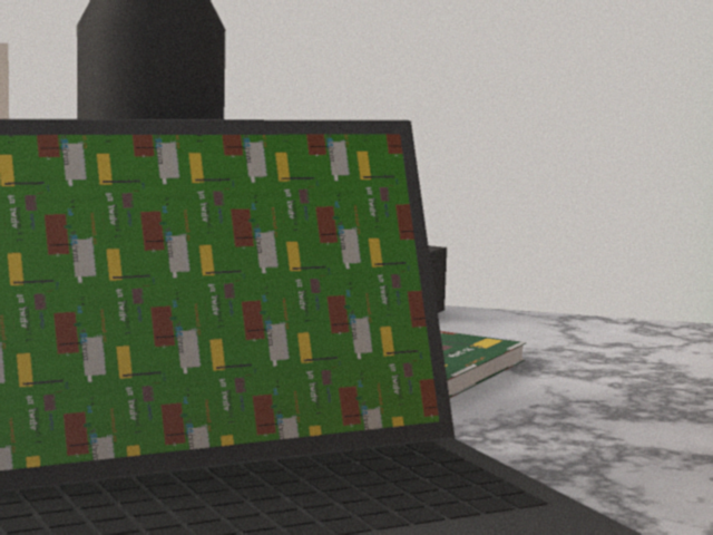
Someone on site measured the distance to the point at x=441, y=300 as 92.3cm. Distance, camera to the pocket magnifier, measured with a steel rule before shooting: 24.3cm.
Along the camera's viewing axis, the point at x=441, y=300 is 92.3cm out.
